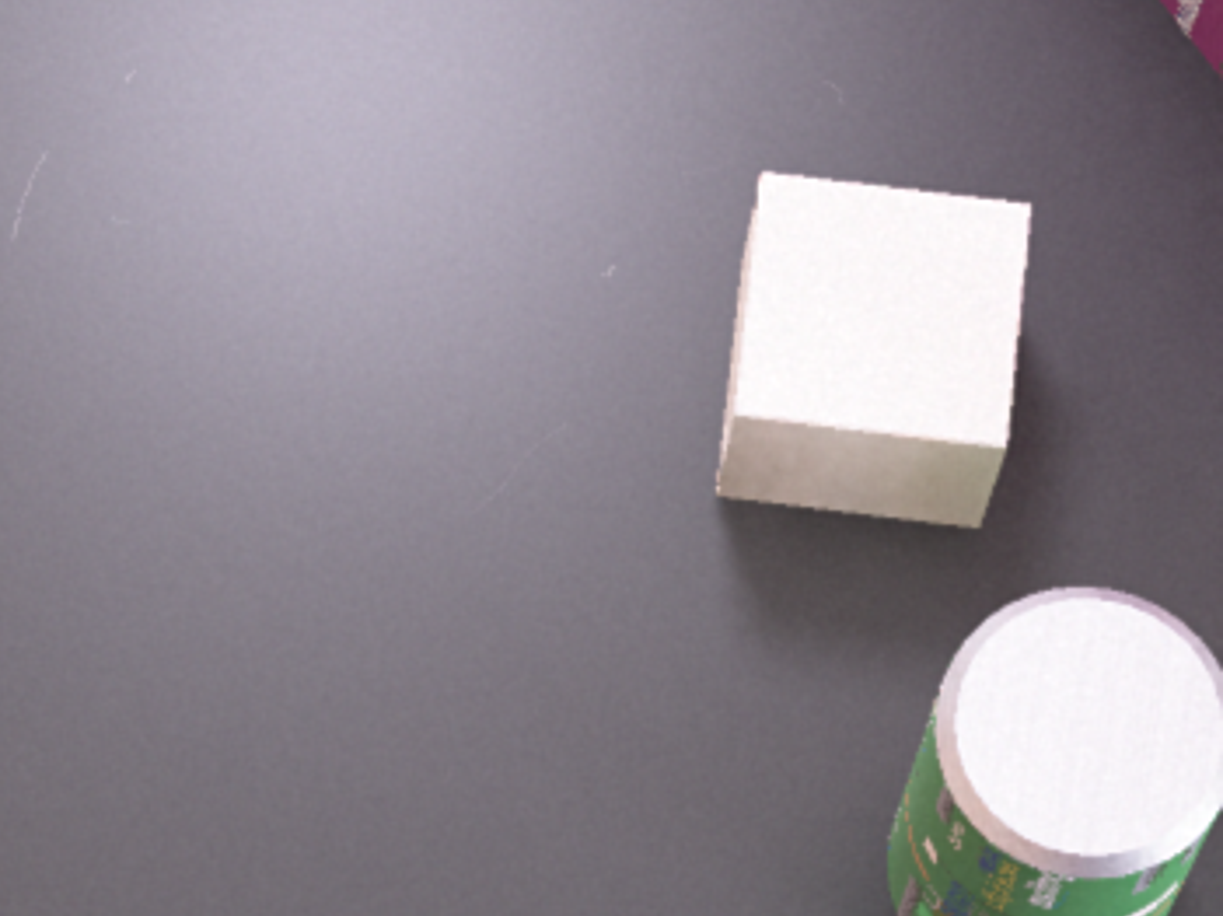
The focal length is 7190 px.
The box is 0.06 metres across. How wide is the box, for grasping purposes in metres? 0.06
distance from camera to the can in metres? 1.46
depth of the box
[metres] 1.55
